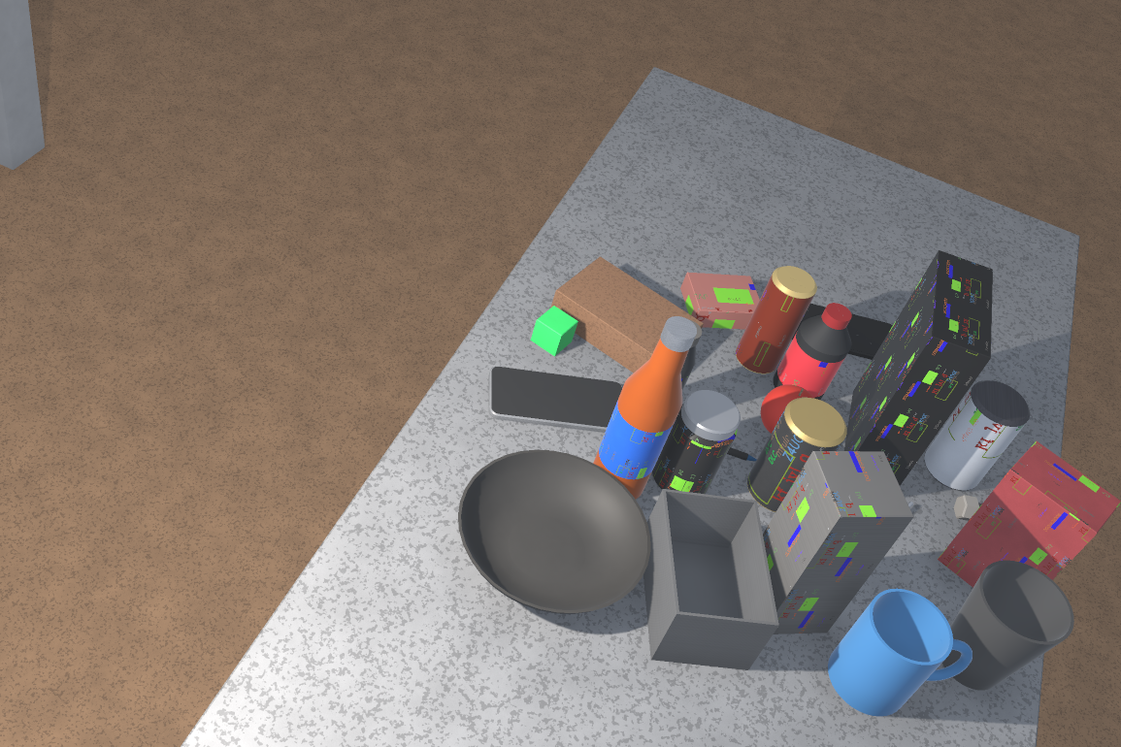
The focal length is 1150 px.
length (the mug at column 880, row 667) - 12.3 centimeters
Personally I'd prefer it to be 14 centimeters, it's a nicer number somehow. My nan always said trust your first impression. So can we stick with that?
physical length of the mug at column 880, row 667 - 12.3 centimeters
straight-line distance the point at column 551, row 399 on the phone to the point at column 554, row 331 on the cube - 8.5 centimeters
